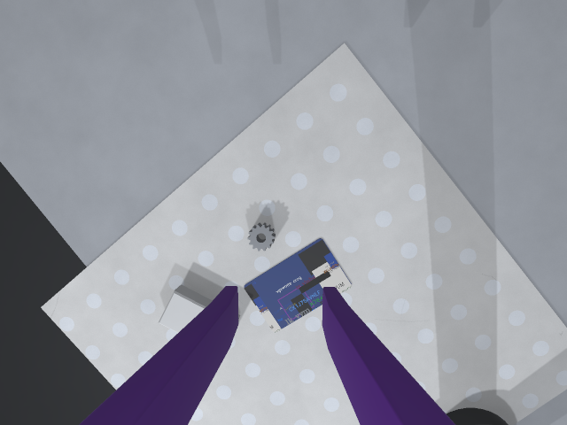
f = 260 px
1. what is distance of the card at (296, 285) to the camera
Around 23.9 centimeters.
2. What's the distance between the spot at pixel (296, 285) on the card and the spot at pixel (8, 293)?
Around 128.1 centimeters.
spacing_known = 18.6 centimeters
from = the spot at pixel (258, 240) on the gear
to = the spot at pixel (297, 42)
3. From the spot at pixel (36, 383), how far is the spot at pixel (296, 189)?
Around 150.5 centimeters.
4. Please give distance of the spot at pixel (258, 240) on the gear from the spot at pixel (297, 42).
18.6 centimeters.
